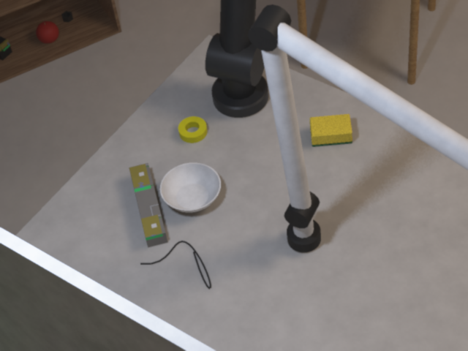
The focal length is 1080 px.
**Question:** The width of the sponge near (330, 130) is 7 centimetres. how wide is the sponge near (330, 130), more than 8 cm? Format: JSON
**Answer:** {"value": false}

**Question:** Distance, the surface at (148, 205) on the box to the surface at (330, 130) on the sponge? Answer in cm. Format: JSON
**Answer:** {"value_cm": 35}

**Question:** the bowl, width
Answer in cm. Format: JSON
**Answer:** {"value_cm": 10}

